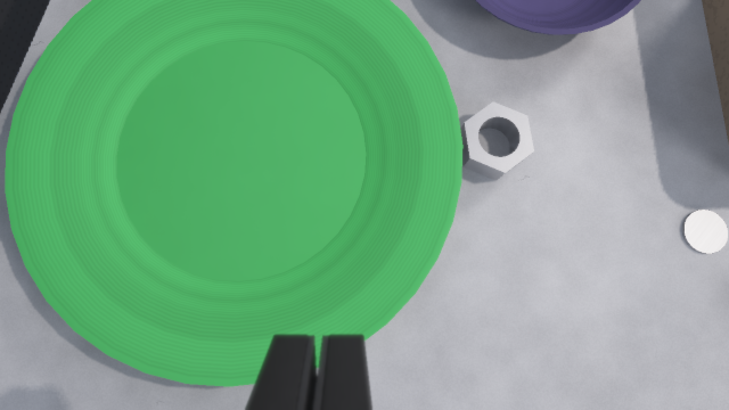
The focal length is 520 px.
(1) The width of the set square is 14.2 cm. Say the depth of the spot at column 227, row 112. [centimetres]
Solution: approximately 26.8 cm
